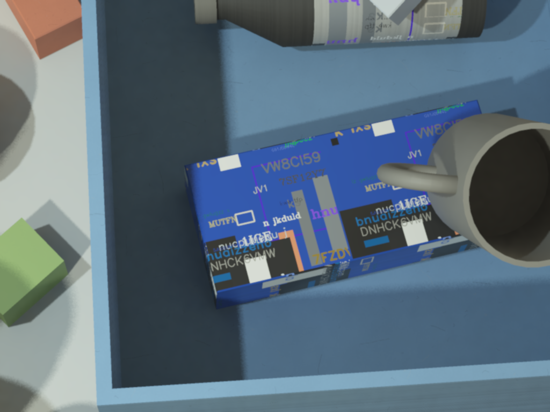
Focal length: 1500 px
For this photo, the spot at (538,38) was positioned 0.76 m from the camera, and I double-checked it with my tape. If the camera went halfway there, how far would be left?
0.38 m.
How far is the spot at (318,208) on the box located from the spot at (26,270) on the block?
Approximately 0.138 m.
